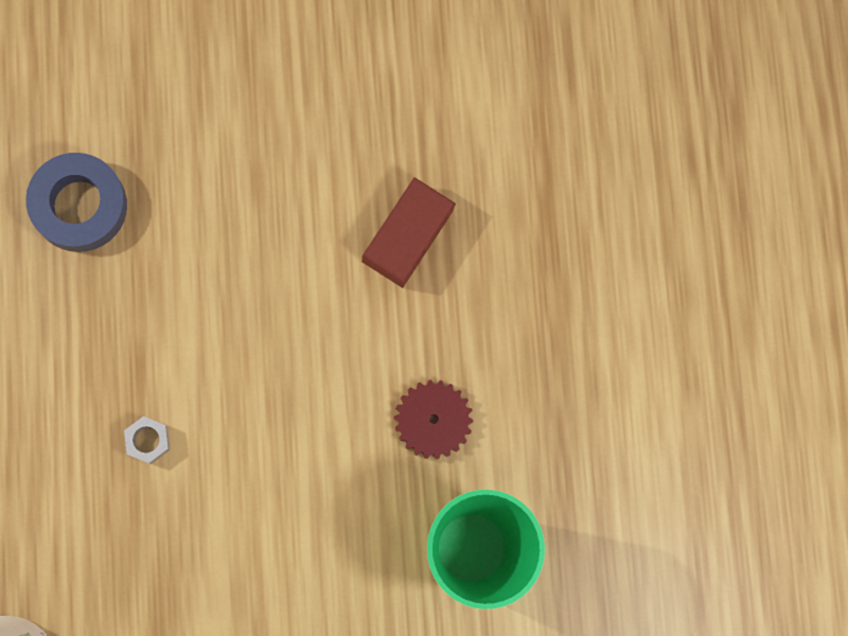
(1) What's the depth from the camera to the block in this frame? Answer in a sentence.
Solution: The camera is 92 cm from the block.
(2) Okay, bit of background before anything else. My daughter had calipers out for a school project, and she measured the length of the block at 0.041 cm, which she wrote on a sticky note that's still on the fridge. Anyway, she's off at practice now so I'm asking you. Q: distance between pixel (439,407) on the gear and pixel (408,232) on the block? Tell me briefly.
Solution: Estimated: 11.3 cm.
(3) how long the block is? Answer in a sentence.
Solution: It looks closer to 6.4 cm, so I'd double-check that 0.041 cm.
